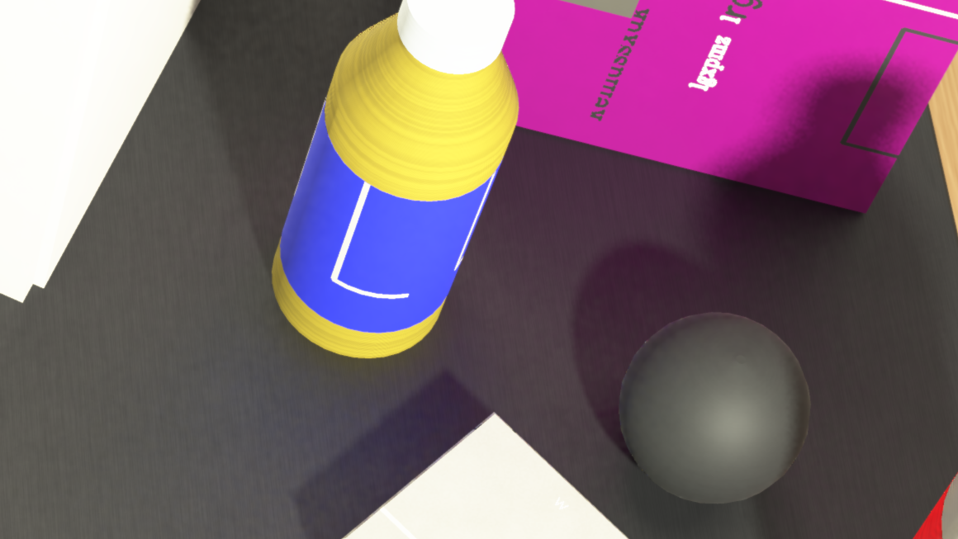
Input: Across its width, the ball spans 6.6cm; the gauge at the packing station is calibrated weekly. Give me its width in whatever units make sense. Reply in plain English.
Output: 6.6cm wide.
